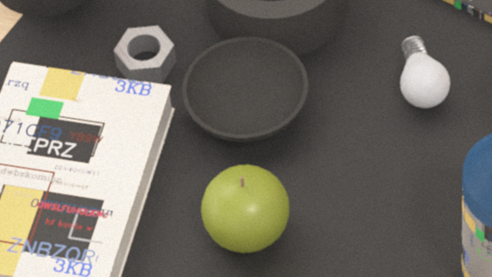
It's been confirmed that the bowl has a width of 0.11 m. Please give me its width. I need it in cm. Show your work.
True span = 11.0 cm, as given
There's nothing to calculate: the width is 11.0 cm.
